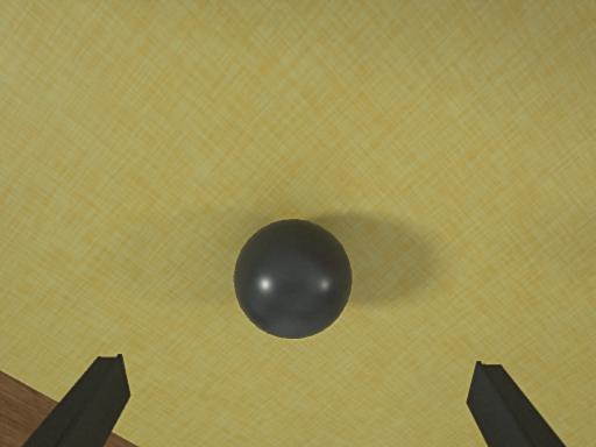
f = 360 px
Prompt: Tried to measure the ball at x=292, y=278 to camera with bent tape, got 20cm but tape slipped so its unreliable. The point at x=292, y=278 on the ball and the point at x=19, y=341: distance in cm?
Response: Approx. 24cm

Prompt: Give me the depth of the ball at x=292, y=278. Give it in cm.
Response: Approx. 19.2cm

